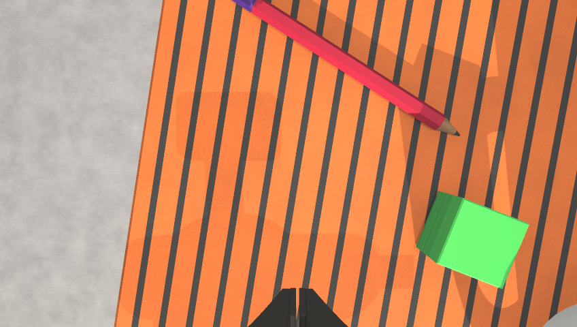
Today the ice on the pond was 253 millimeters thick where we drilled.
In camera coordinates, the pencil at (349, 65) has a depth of 195 millimeters.
